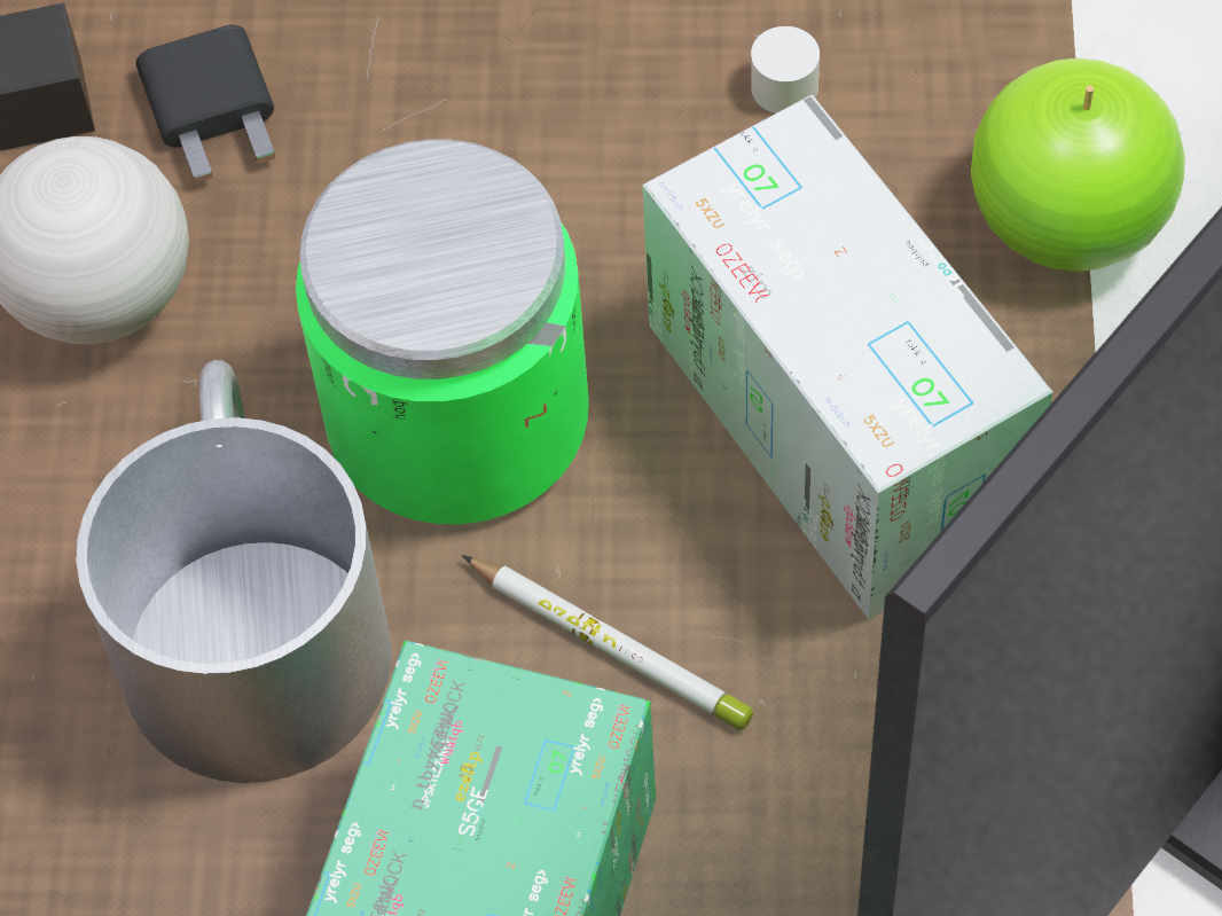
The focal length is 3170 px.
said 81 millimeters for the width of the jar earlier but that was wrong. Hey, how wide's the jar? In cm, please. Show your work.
Depth ≈ 94.7 cm
Opposite edges: (307, 351), (581, 312)
Span in the image = √((581 − 307)² + (351 − 312)²) = 277 px
Physical span = depth × span in the image / focal length = 94.7 × 277 / 3170 = 8.3 cm
